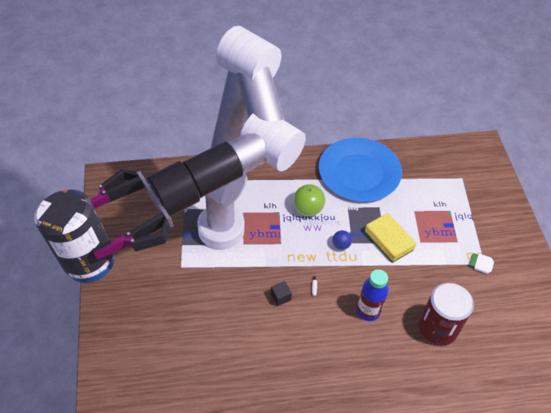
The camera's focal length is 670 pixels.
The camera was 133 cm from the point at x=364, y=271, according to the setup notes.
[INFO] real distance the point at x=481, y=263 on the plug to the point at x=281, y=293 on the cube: 41 cm
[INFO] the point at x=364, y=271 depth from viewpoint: 133 cm
